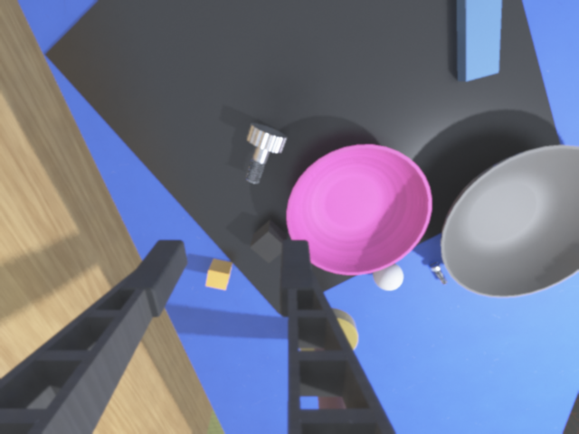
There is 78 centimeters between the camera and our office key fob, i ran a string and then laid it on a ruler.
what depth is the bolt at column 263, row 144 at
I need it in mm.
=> 284 mm
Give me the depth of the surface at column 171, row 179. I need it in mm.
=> 340 mm
